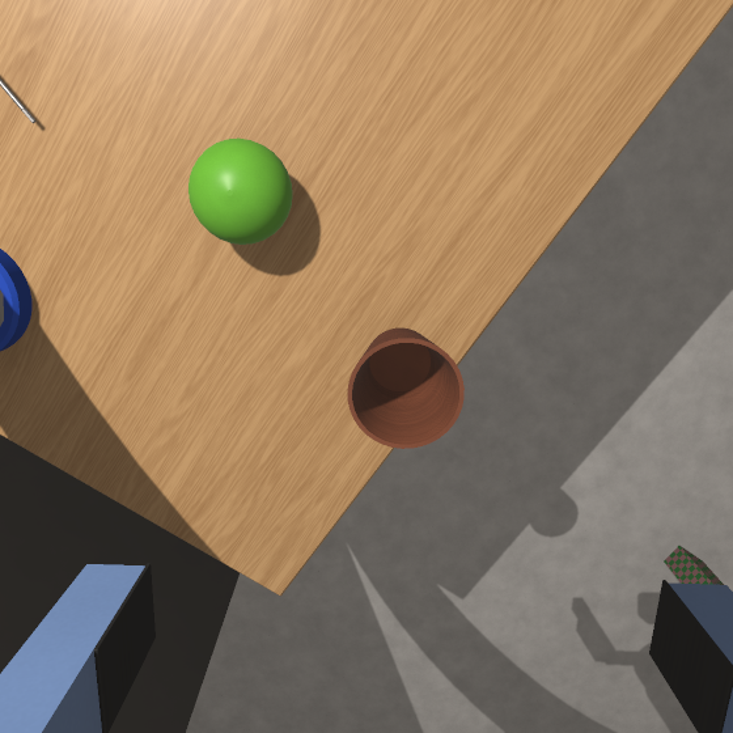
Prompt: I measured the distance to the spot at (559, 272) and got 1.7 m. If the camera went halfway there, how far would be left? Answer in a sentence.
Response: That would be 0.85 m.

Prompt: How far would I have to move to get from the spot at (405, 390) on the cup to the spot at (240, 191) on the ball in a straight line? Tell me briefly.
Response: Straight line: 0.249 m.

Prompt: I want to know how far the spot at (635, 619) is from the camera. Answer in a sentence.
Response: It's 2.026 m away.

